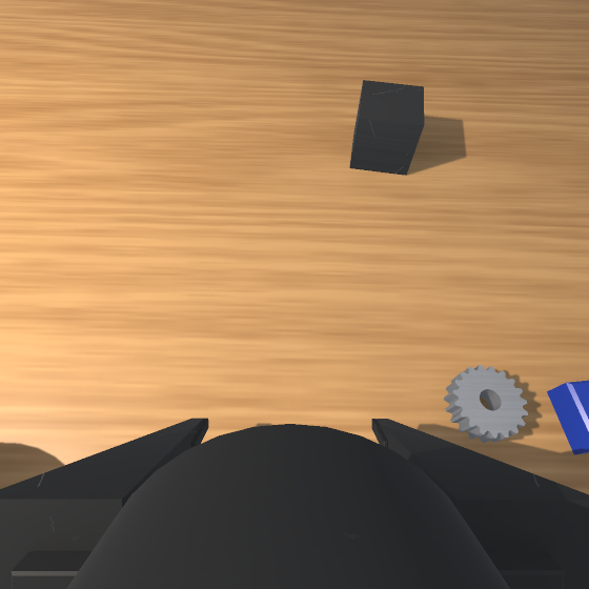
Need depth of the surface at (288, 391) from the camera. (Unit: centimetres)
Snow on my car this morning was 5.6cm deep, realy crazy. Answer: approx. 18.6cm
